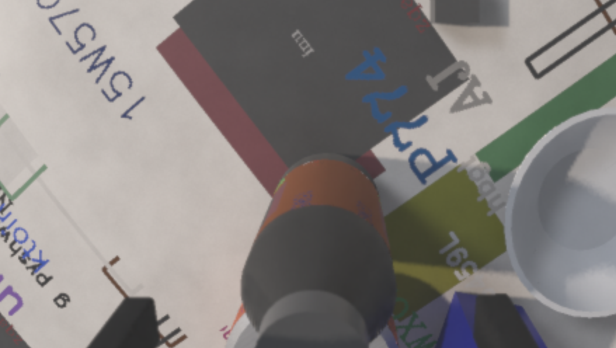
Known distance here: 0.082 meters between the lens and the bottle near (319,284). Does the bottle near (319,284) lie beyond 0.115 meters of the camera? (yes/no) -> no
